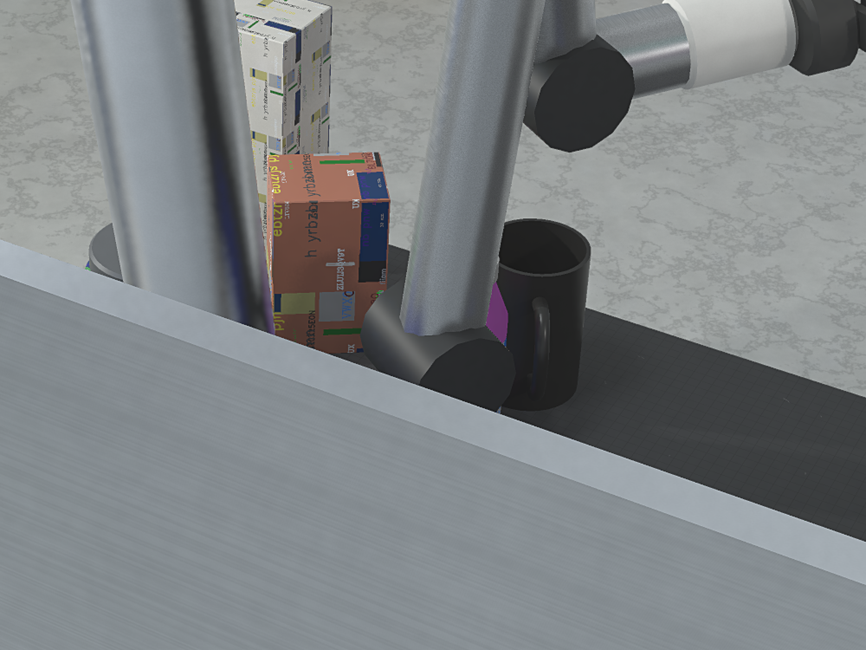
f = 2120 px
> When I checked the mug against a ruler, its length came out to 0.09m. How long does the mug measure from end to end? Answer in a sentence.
The longest visible dimension of the mug is 0.09m.
